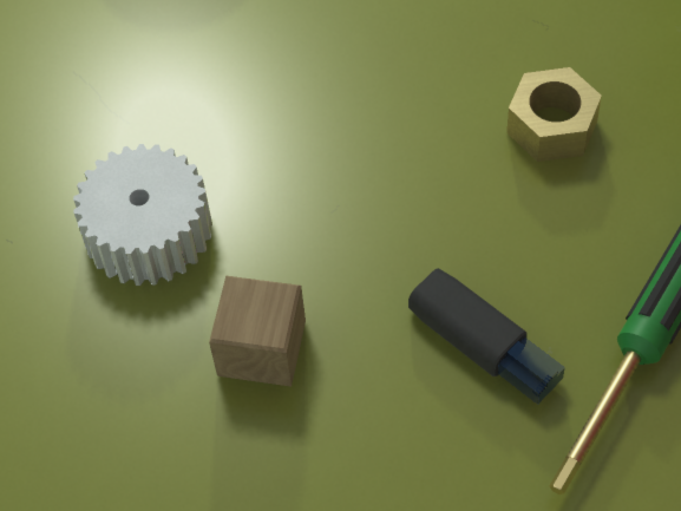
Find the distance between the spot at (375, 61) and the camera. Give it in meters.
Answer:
0.511 meters.
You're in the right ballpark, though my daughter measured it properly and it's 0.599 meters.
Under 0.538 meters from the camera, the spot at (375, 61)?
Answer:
No.
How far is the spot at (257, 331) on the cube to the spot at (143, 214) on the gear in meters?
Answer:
0.067 meters.
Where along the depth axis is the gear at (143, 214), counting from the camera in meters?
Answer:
0.539 meters.
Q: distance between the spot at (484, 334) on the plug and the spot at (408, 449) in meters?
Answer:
0.046 meters.
